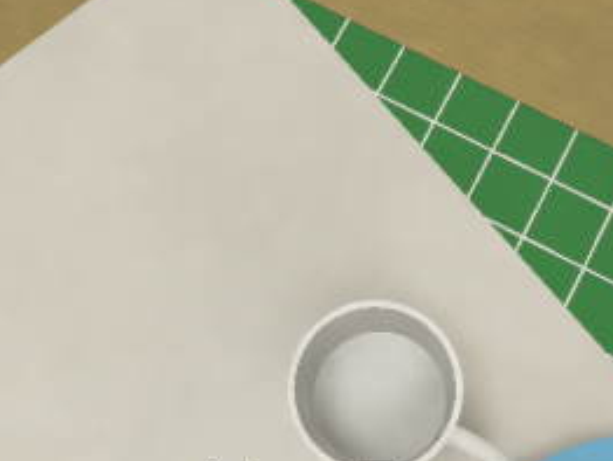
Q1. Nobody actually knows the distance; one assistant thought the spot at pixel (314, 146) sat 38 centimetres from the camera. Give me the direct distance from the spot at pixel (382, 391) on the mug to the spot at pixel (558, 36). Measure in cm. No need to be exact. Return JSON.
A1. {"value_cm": 107}

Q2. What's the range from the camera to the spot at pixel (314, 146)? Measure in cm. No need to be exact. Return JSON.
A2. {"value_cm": 56}

